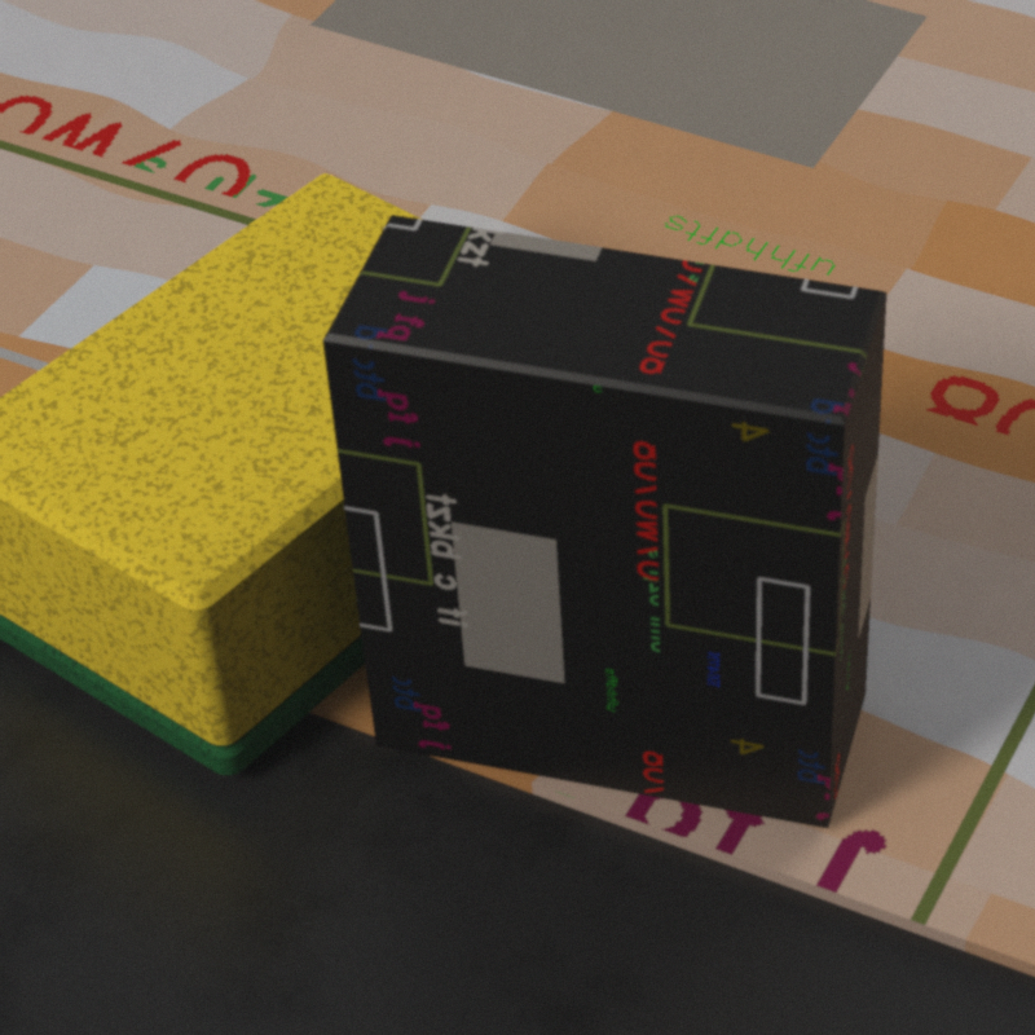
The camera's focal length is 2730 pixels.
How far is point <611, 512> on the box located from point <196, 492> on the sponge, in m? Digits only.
0.07

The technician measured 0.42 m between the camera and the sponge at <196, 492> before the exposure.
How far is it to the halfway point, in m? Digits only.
0.21

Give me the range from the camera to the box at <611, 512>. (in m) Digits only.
0.39

